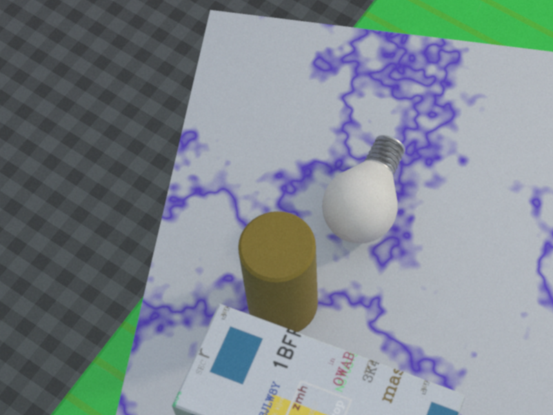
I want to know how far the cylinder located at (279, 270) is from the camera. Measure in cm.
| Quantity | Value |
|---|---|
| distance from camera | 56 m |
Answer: That 56 m doesn't fit this picture. I'd estimate 56.4 cm.
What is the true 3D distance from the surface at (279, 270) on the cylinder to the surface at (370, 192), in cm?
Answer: Roughly 7.7 cm.
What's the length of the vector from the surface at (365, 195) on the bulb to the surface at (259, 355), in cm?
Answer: Roughly 18.6 cm.
